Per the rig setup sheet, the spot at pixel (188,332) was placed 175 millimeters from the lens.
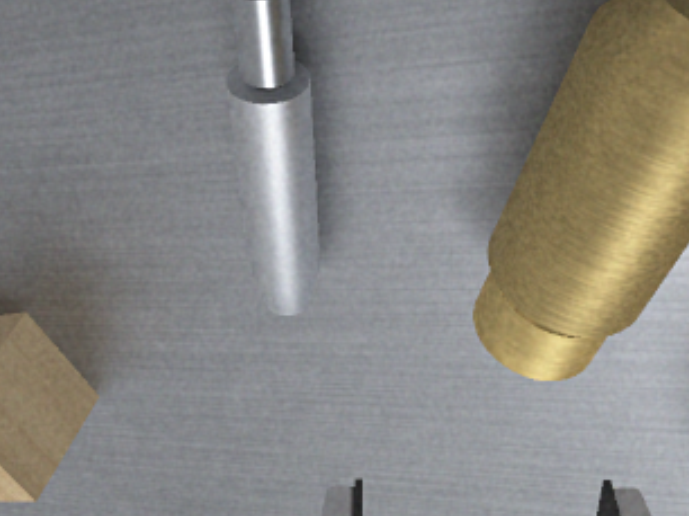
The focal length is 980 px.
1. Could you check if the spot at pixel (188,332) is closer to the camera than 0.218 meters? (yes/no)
Yes
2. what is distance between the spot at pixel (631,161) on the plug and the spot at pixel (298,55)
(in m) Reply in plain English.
It comes to 0.048 meters.
